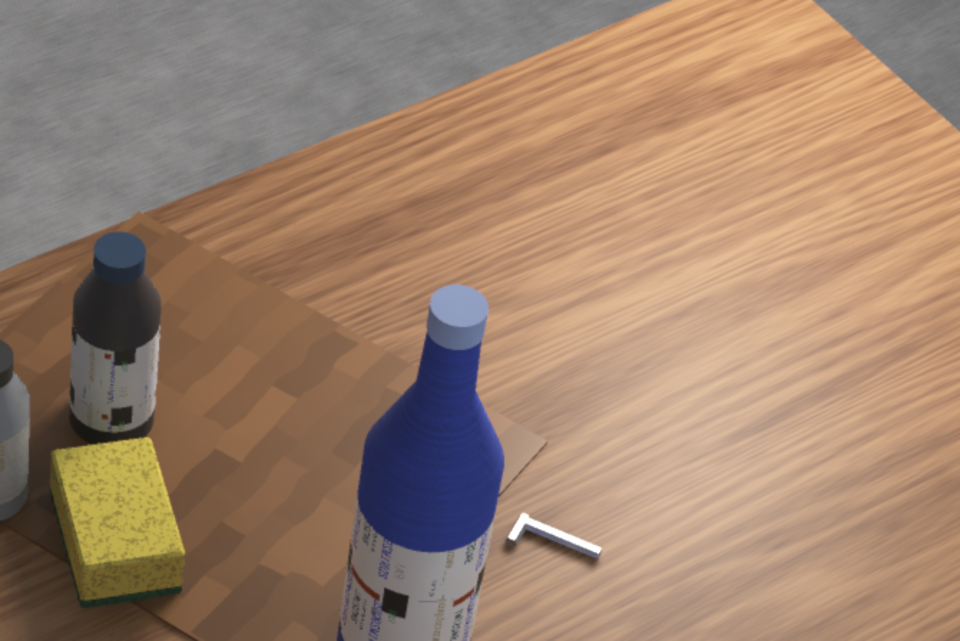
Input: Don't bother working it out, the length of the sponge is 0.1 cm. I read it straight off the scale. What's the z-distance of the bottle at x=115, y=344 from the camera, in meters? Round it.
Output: About 1.8 m.
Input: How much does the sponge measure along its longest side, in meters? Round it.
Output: Roughly 0.1 m. The 0.1 cm figure must have the wrong number or unit.
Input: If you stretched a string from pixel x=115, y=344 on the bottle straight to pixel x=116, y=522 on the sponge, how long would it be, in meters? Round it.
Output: About 0.1 m.
